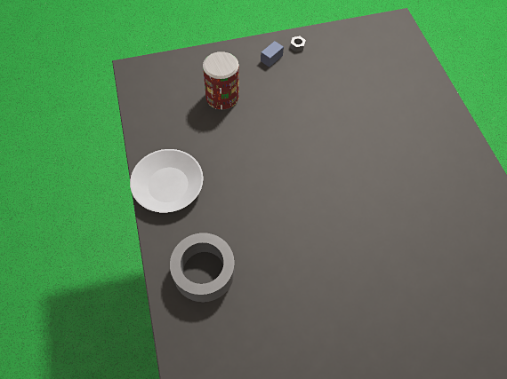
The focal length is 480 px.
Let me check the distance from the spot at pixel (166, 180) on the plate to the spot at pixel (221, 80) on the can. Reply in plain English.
Straight line: 23.3 cm.
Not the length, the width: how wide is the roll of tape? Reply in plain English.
I'd put it at 11.2 cm.
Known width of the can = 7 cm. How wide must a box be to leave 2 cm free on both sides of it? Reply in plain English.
That comes to 11 cm.
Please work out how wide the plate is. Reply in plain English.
14.7 cm wide.
